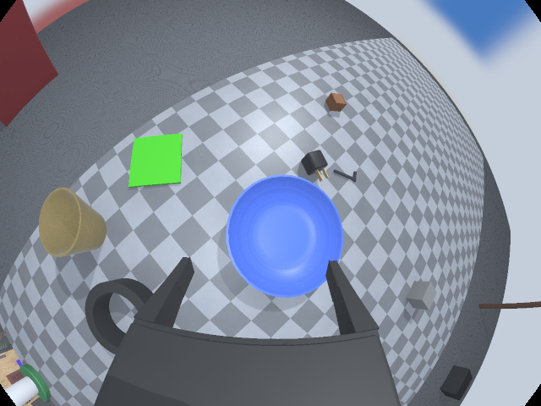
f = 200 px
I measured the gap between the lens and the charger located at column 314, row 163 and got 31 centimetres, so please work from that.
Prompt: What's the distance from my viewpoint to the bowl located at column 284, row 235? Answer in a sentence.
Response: Along the camera's viewing axis, the bowl located at column 284, row 235 is 29.7 centimetres out.

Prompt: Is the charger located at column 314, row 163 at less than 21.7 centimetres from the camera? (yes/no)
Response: no

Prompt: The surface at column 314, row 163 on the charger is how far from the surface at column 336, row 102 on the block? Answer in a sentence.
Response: In the real scene, the surface at column 336, row 102 on the block and the surface at column 314, row 163 on the charger are separated by 17 centimetres, point to point.

